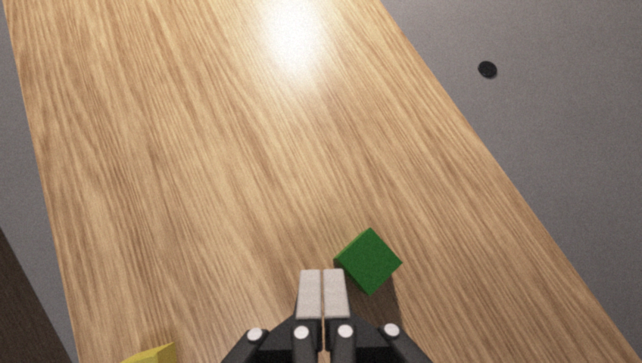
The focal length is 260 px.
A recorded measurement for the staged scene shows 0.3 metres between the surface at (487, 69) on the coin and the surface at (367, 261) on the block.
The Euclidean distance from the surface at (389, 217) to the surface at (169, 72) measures 0.31 metres.
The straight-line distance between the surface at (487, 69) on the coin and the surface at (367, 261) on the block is 0.3 metres.
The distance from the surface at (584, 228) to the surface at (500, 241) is 0.1 metres.
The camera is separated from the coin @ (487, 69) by 0.34 metres.
